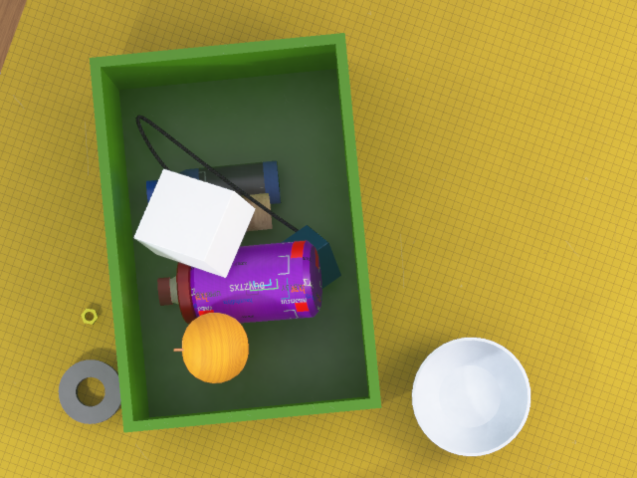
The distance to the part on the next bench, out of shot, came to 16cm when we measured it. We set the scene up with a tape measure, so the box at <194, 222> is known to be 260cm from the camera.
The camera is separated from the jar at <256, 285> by 263cm.
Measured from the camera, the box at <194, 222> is 260cm away.
